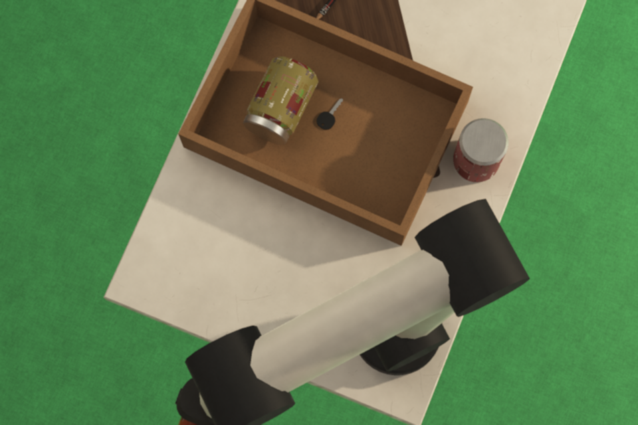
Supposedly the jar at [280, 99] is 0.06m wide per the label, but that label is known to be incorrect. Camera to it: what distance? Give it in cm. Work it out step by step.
True span ≈ 7.9 cm
Endpoints: (257, 88), (303, 111)
Span in pixels = √((303 - 257)² + (111 - 88)²) = 51 px
Focal length ≈ 1300 px
Depth = focal length · true span / span in pixels = 1300 · 7.9 / 51 = 201.4 cm
